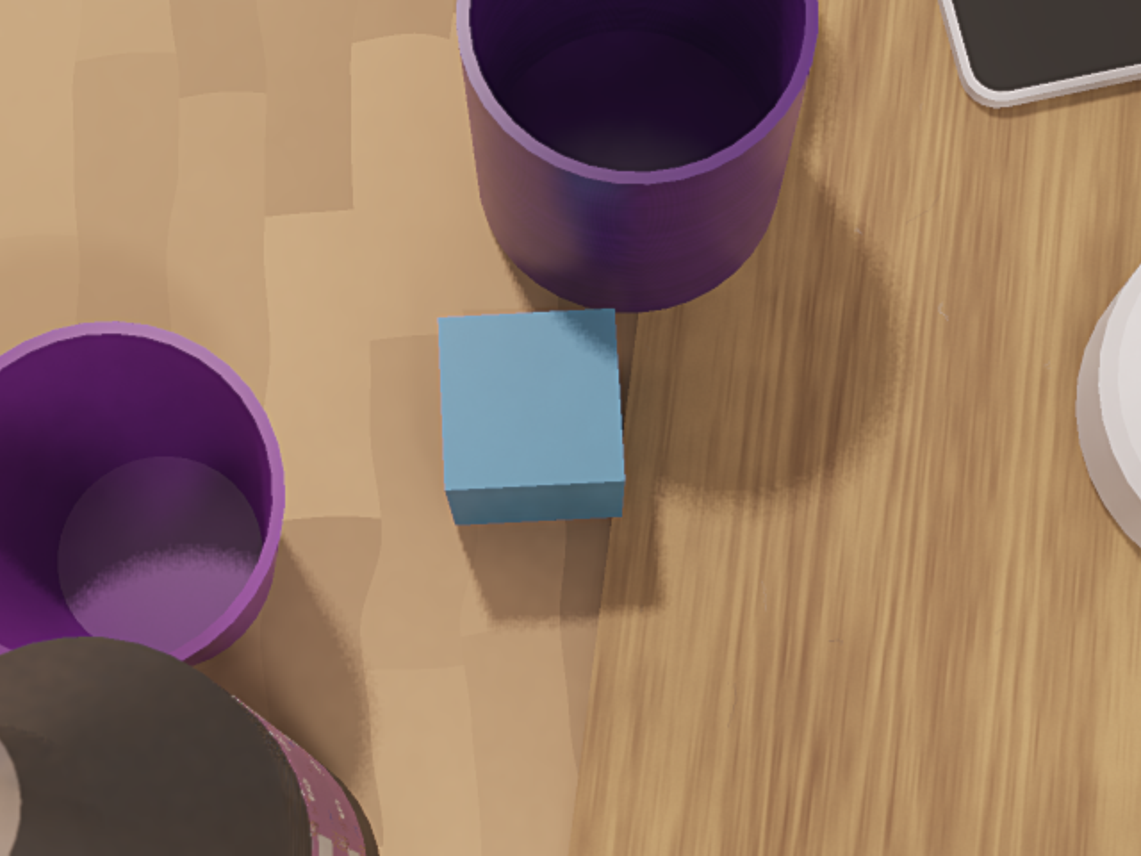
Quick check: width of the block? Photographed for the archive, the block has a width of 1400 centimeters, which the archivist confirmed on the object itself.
I think there's been a mix-up: it looks like 4.4 centimeters, not 1400 centimeters.

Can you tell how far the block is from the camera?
54.9 centimeters

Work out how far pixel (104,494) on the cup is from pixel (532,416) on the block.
12.5 centimeters

